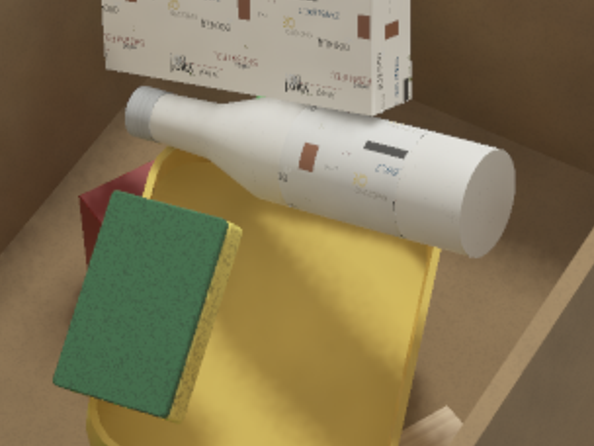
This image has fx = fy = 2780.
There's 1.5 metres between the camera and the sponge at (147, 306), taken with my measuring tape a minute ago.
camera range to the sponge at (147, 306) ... 1.5 metres
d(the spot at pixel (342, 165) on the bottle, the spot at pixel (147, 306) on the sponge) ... 0.13 metres
